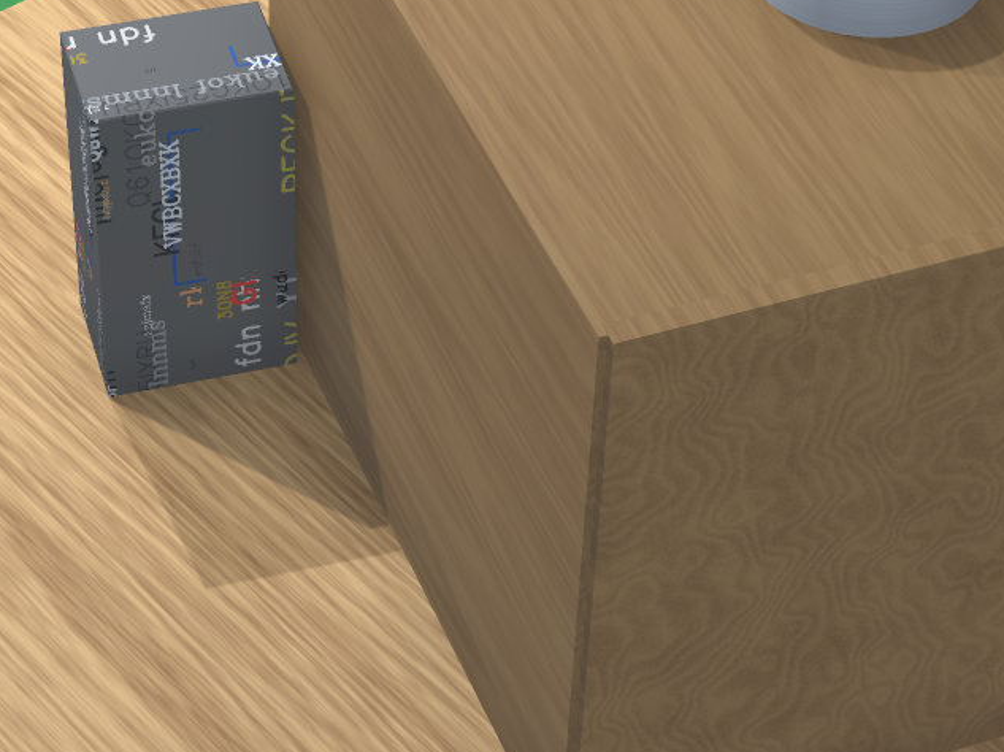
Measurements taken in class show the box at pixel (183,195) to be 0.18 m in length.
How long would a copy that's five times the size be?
0.9 m
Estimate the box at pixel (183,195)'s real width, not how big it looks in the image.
0.11 m
